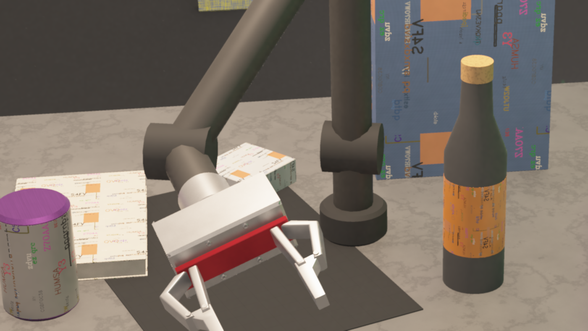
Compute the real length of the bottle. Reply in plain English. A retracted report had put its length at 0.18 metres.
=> The overall length of the bottle works out to 0.24 metres.
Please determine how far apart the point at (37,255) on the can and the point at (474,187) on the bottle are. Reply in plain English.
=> The distance from the point at (37,255) on the can to the point at (474,187) on the bottle is 0.41 metres.
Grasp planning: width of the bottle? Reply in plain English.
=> Edge to edge, the bottle spans 0.06 metres.
